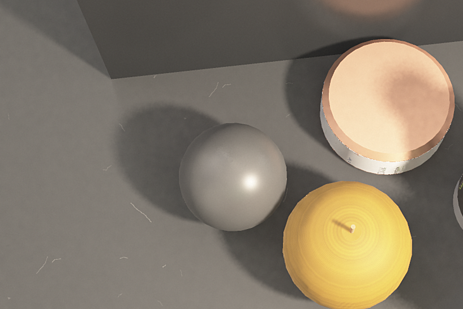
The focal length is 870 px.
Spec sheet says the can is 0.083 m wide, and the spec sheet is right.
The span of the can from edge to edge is 0.083 m.
